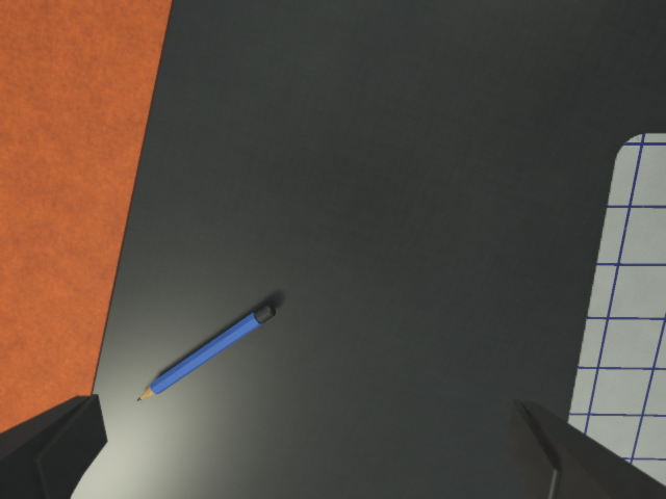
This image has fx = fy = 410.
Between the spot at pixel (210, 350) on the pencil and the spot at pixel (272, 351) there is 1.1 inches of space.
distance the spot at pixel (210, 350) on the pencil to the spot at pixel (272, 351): 1.1 inches.
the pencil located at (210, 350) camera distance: 7.4 inches.
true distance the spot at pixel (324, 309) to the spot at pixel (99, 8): 41.6 inches.
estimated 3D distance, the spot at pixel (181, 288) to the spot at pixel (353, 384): 3.6 inches.
